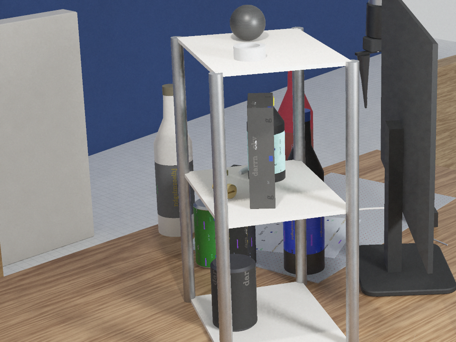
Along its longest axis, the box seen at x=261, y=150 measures 0.6ft.
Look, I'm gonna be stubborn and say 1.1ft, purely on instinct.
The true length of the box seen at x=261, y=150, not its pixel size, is 0.6ft.
